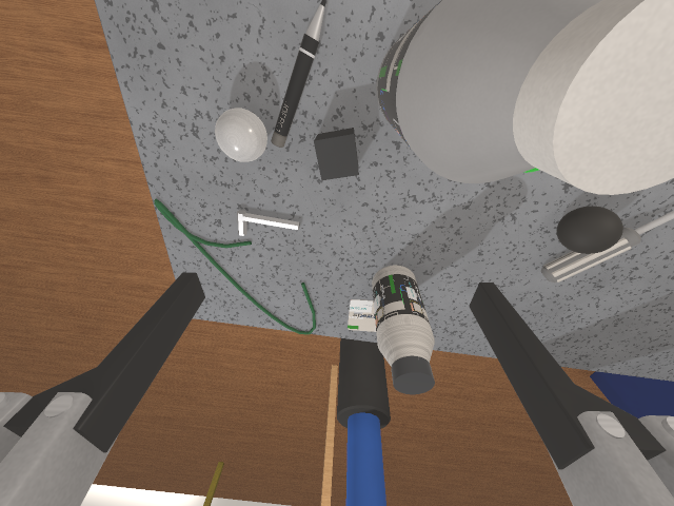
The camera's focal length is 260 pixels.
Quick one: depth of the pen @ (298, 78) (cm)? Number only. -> 17.4
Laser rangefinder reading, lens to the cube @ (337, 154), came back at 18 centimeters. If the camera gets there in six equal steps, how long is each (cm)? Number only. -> 3
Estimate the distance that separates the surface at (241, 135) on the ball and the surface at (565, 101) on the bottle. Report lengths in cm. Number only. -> 17.3
